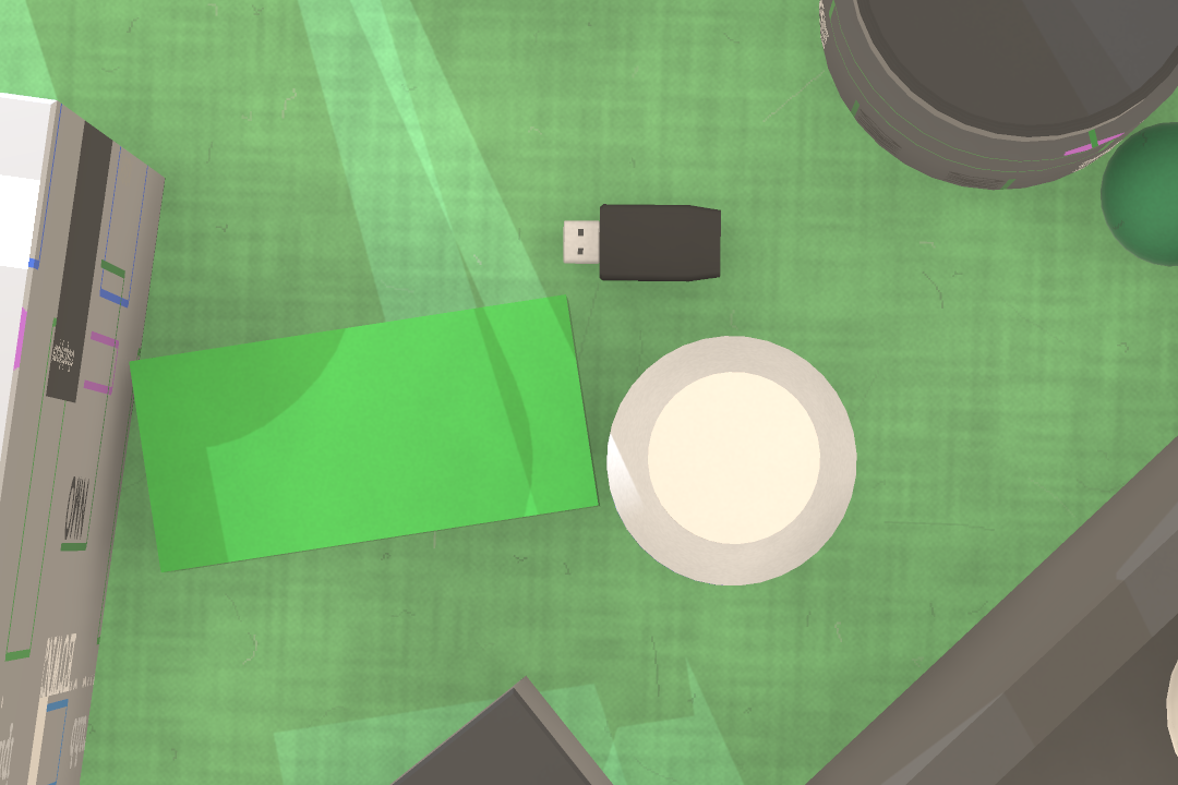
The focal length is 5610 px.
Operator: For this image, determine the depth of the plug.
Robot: 108.2 cm
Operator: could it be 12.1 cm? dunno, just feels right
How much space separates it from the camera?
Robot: 108.2 cm
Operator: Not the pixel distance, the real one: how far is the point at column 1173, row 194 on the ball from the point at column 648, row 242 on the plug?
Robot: 10.2 cm
